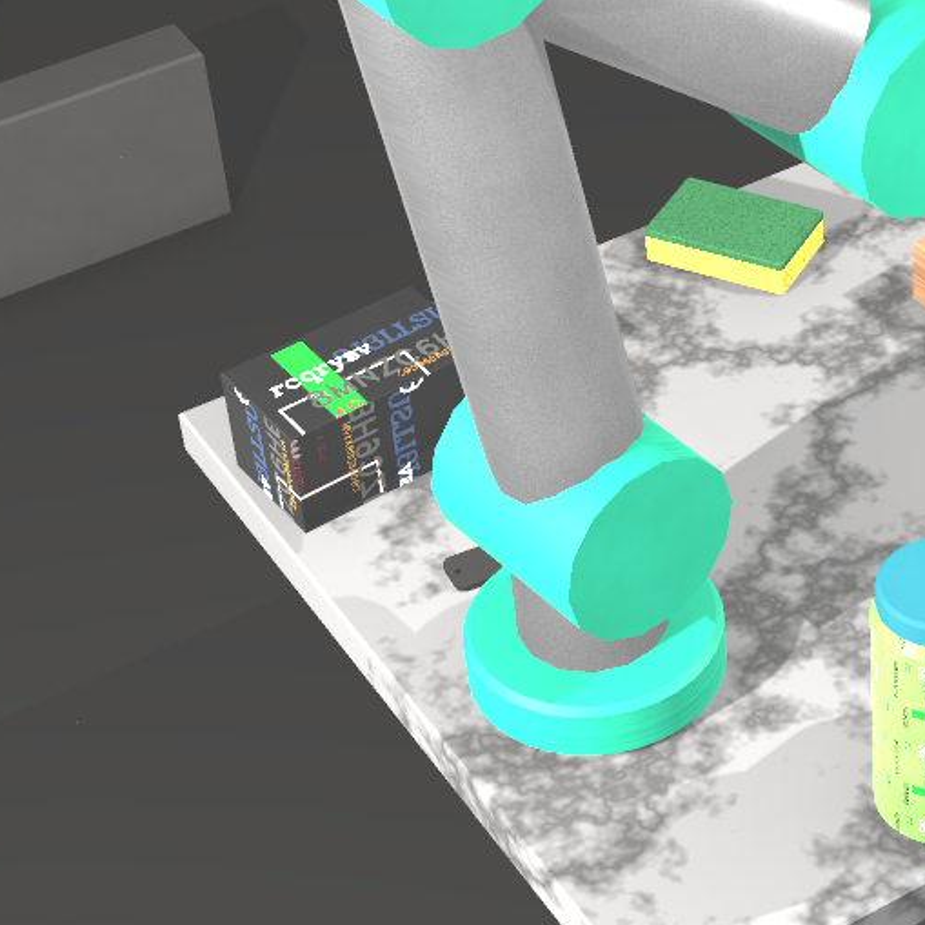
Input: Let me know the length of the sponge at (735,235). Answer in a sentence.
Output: The longest visible dimension of the sponge at (735,235) is 0.1 m.
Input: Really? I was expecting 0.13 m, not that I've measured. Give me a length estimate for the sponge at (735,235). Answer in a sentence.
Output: The true length of the sponge at (735,235), not its pixel size, is 0.1 m.
